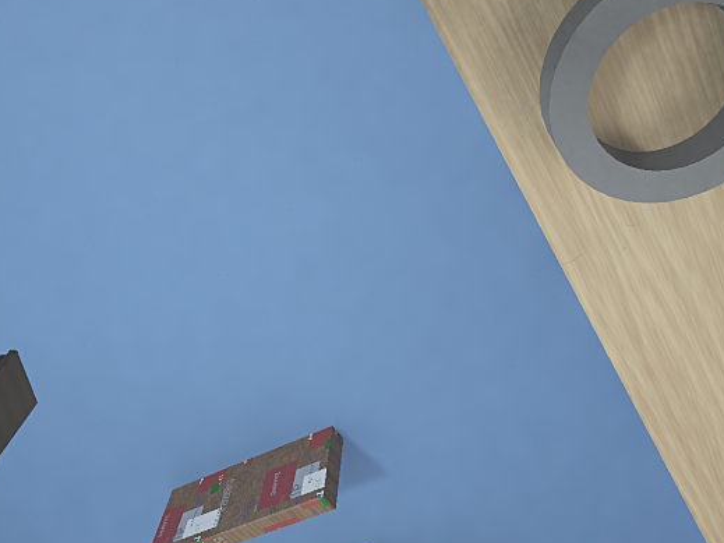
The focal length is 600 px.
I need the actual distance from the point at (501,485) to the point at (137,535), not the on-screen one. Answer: About 1173 mm.
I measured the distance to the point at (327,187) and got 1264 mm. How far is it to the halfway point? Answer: That comes to 632 mm.
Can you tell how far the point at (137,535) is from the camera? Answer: 1989 mm from the camera.
